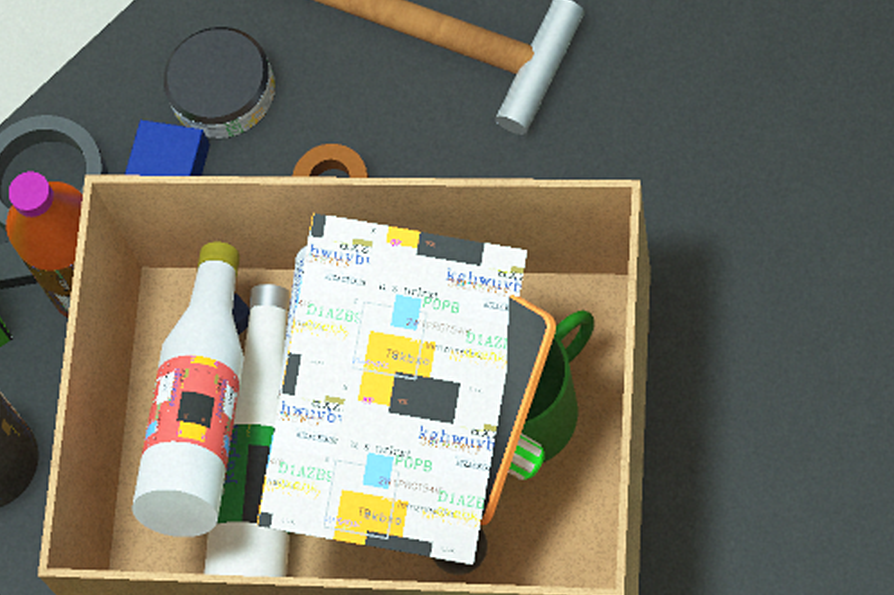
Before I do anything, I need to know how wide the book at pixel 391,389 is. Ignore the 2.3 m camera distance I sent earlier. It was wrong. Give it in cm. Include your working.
Depth: about 185.1 cm
Opposite edges: (284, 369), (498, 407)
Span in pixels = sqrt((498 - 284)^2 + (407 - 369)^2) = 217 px
Focal length: about 2670 px
Physical span = depth * span in pixels / focal length = 185.1 * 217 / 2670 = 15.0 cm
